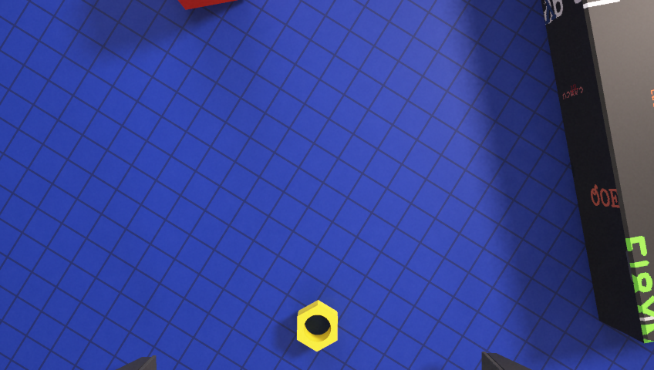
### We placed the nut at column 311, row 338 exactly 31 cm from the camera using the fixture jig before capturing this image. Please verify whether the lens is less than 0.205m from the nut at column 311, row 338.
no

